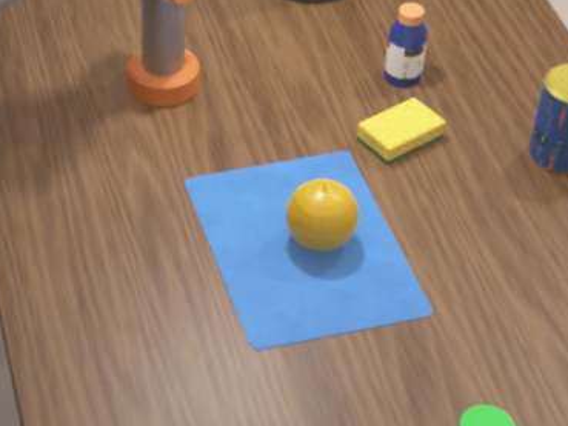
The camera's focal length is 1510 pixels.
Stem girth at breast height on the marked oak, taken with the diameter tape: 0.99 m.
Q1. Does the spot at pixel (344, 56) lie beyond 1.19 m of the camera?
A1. yes

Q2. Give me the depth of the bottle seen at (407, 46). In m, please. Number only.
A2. 1.87

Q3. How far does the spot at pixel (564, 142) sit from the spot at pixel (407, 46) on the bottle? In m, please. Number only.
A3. 0.23

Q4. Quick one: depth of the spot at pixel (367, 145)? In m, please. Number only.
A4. 1.82

